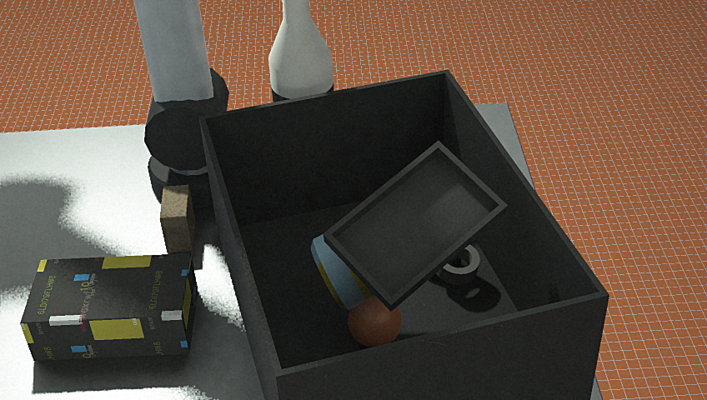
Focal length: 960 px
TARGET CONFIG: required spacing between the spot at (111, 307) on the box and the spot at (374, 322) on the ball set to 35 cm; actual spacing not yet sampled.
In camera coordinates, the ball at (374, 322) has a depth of 98.9 cm.
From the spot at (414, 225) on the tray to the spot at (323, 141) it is 23.6 cm.
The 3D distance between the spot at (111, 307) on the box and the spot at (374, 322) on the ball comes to 27.8 cm.
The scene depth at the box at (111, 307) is 100.8 cm.
